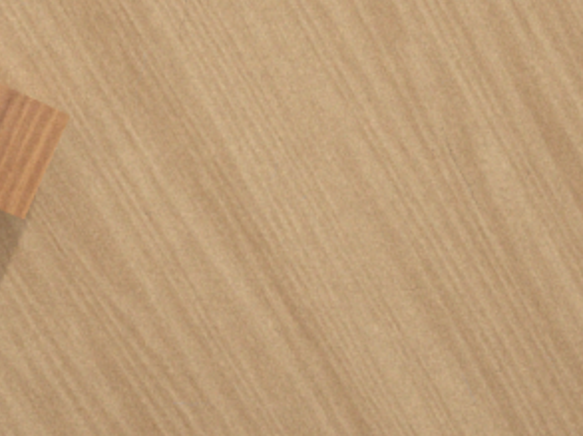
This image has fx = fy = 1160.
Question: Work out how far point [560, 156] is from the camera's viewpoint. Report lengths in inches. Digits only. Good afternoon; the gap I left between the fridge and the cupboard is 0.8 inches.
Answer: 11.2

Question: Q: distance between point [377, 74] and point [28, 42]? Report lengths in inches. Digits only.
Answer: 3.1

